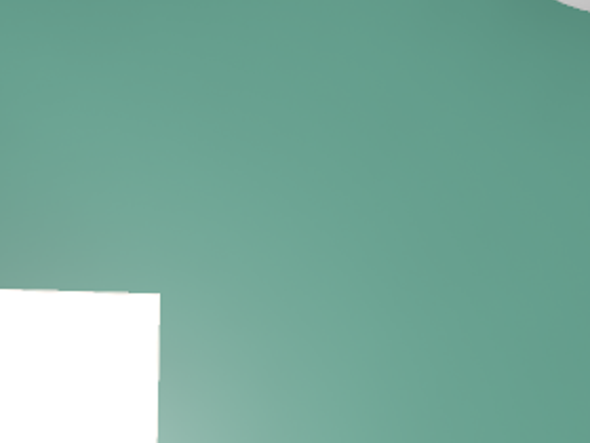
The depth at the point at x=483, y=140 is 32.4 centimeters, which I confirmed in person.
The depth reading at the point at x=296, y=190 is 31 centimeters.
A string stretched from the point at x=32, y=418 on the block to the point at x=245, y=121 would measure 10.9 centimeters.
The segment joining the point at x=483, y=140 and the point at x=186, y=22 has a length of 8.6 centimeters.
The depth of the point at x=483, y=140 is 32.4 centimeters.
